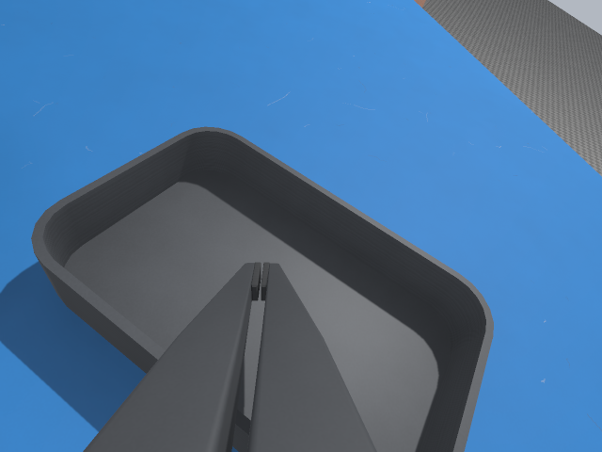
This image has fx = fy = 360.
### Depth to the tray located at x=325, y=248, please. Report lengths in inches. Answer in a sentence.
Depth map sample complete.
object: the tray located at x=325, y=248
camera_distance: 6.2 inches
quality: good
The camera is 6.2 inches from the tray located at x=325, y=248.

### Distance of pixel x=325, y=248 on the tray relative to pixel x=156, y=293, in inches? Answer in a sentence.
I get 2.8 inches.

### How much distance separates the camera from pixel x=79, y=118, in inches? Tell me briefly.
Depth: 6.9 inches.

